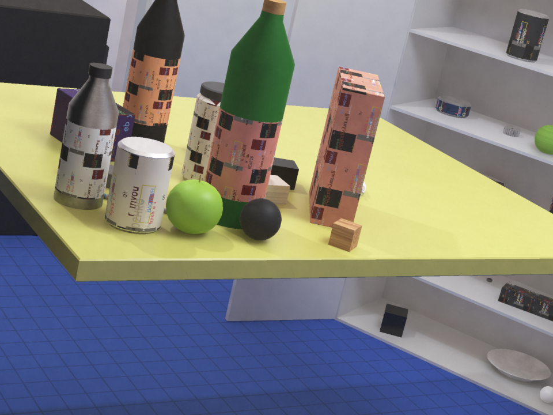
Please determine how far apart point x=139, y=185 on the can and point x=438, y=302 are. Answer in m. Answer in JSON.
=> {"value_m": 1.8}
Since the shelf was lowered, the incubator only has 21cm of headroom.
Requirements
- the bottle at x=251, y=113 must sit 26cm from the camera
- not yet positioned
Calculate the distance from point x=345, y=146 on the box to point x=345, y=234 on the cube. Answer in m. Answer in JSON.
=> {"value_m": 0.13}
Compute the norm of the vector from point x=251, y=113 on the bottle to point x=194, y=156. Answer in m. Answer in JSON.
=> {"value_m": 0.21}
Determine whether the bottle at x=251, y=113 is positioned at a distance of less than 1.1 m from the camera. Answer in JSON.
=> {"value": false}
